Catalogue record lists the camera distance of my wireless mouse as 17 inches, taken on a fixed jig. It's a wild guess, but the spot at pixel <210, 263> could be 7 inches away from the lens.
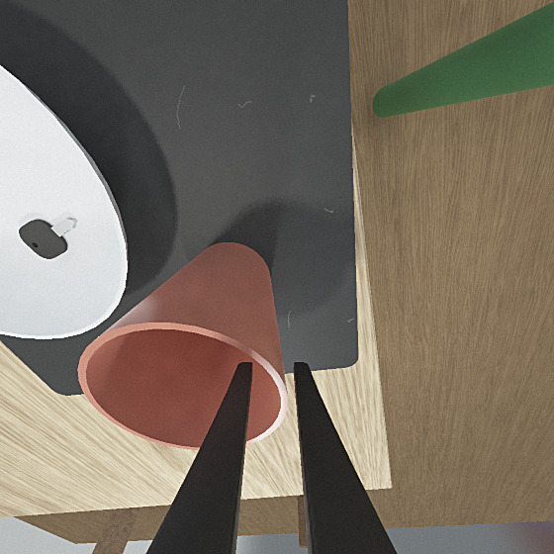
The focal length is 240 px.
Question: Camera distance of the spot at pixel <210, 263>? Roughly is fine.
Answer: About 5 inches.

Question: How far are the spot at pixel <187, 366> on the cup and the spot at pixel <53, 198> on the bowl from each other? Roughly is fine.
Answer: About 6 inches.

